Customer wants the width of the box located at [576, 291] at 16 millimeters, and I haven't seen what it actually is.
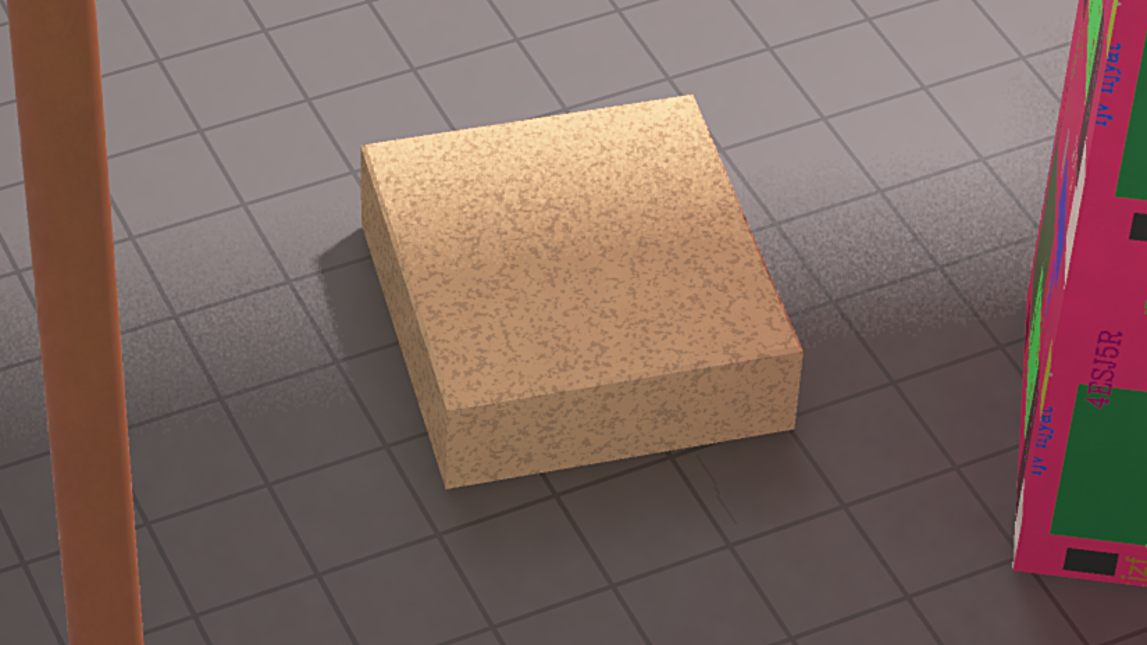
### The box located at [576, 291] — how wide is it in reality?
69 millimeters

